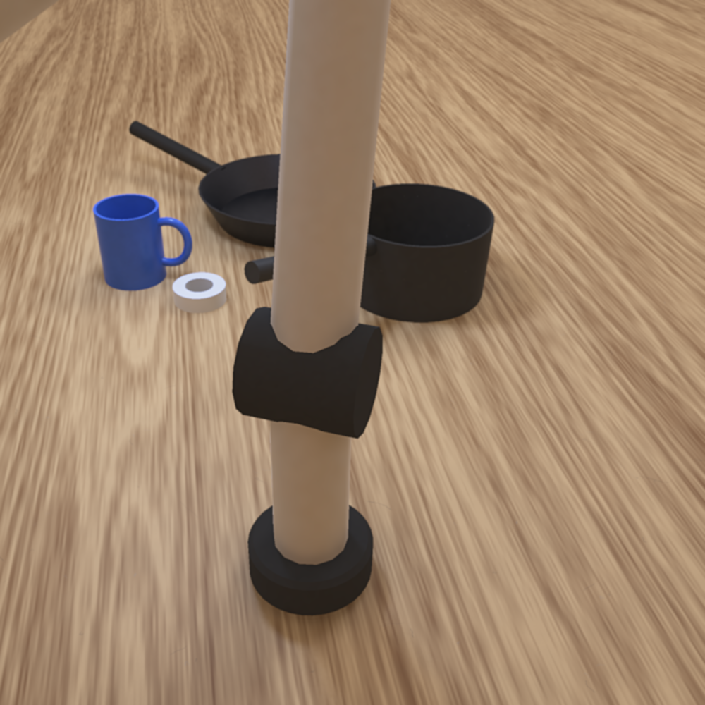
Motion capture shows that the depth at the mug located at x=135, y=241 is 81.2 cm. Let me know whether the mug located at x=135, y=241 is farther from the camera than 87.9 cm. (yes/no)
No.
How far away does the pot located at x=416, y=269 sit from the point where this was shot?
Approx. 77 cm.
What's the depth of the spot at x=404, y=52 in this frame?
Approx. 166.1 cm.
